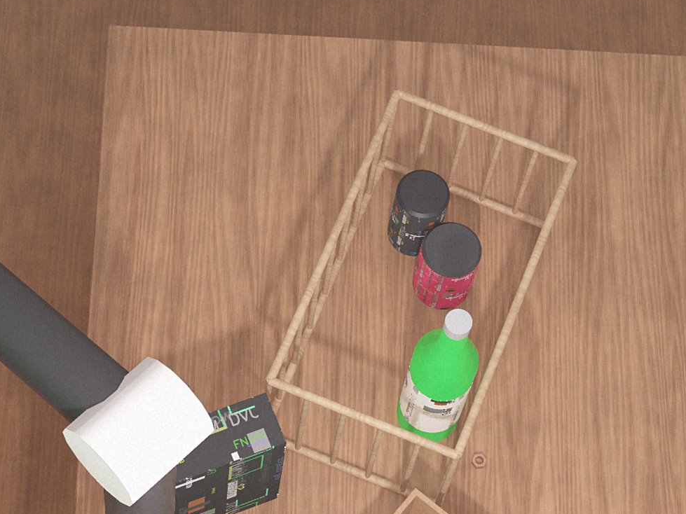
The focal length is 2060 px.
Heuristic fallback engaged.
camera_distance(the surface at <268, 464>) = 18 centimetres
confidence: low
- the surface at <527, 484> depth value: 250 centimetres
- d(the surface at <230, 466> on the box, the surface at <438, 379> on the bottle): 26 centimetres
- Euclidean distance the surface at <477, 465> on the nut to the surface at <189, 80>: 63 centimetres
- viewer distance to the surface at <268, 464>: 233 centimetres
